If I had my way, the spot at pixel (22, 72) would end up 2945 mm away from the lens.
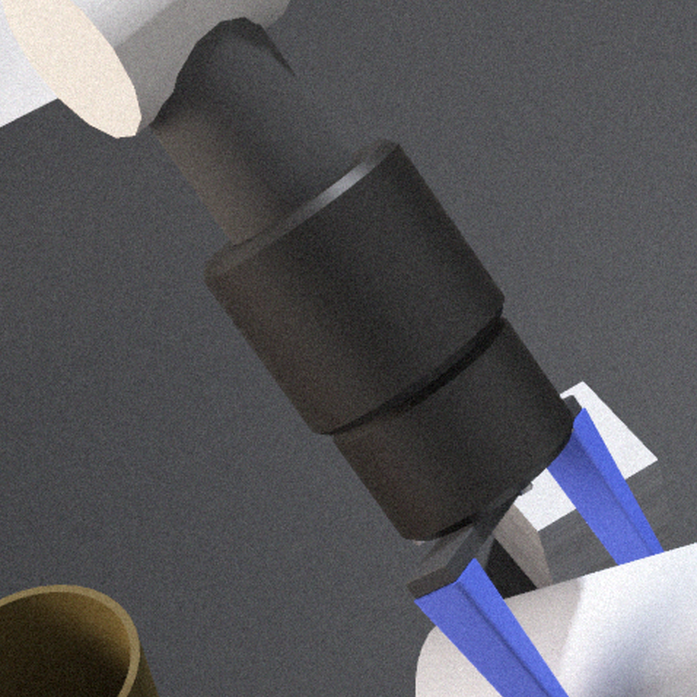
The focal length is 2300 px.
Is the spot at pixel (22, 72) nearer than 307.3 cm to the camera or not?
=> Yes
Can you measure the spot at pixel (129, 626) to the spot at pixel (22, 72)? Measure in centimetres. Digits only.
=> 175.3
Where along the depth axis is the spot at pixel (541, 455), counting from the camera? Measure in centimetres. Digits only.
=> 64.5
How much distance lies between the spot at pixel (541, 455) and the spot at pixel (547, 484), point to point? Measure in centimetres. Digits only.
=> 18.4
